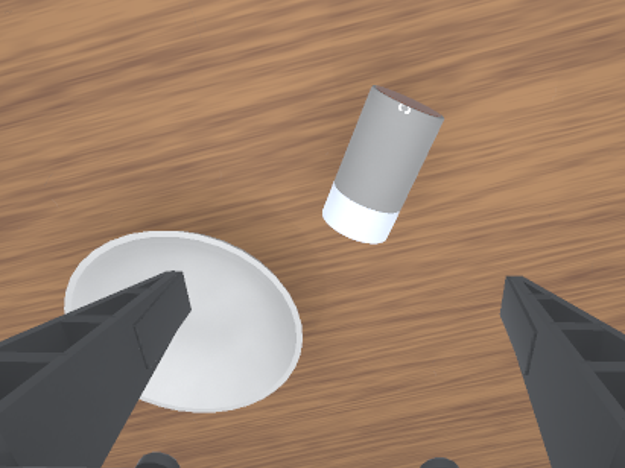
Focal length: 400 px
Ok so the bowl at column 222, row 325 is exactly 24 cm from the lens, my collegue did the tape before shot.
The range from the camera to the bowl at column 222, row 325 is 24 cm.
